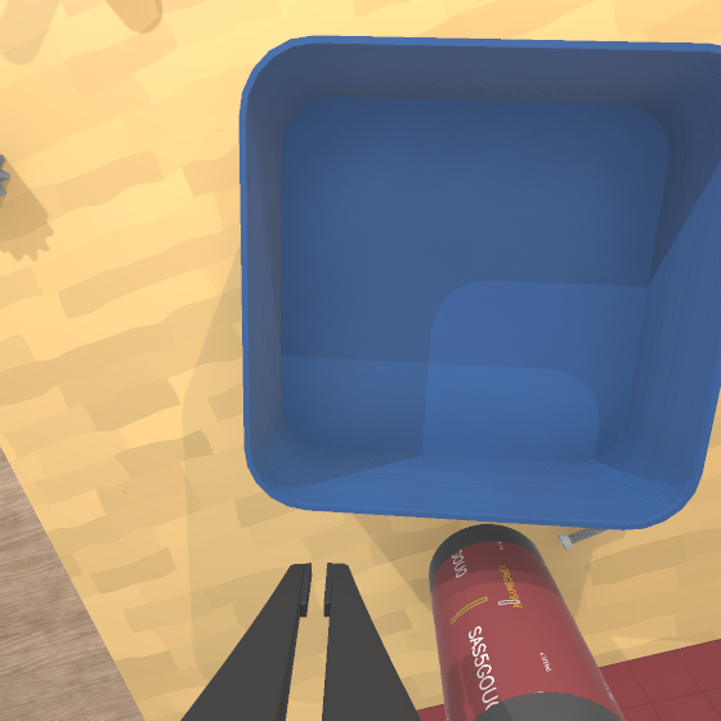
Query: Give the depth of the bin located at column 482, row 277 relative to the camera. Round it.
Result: 0.21 m
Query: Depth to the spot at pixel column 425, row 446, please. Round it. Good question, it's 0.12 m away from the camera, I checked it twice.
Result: 0.12 m
